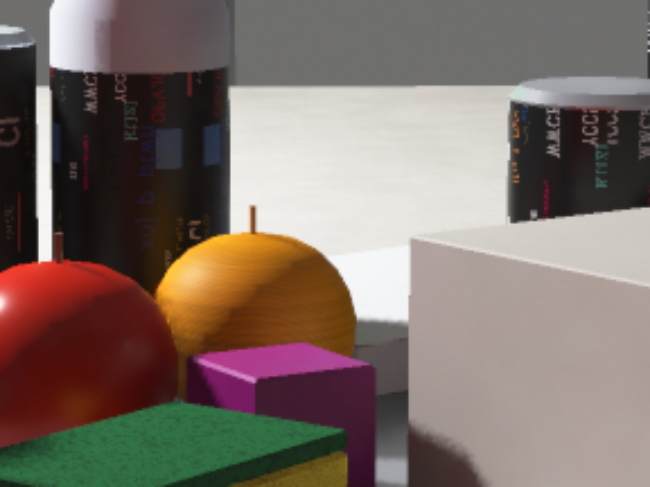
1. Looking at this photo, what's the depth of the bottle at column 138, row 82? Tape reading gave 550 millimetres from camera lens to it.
550 millimetres
